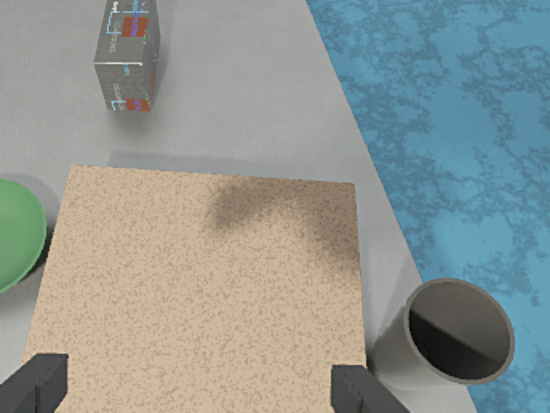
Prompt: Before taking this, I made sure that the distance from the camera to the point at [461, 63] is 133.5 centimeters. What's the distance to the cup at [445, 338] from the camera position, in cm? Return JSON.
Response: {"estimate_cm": 34.4}

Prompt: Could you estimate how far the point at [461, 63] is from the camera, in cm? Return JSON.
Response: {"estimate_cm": 133.5}

